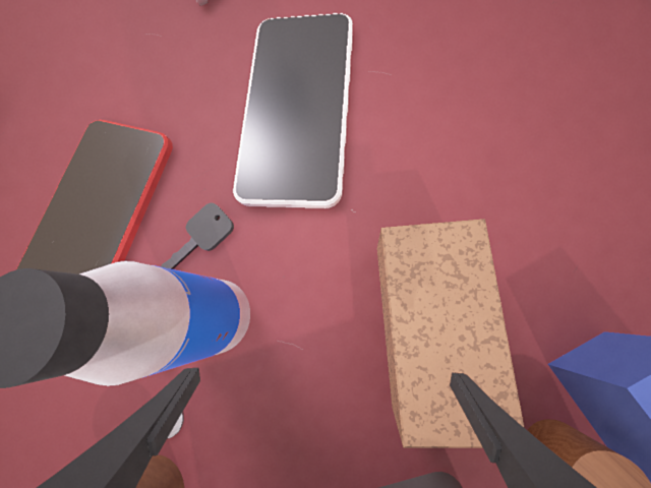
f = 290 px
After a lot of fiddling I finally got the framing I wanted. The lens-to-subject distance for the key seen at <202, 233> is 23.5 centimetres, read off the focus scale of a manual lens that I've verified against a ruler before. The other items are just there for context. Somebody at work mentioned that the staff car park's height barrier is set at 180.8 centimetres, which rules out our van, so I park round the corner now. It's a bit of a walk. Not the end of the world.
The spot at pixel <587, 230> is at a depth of 20.2 centimetres.
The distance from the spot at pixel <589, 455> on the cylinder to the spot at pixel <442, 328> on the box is 9.2 centimetres.
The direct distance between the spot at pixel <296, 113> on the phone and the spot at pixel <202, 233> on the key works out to 12.6 centimetres.
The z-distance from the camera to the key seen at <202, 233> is 23.5 centimetres.
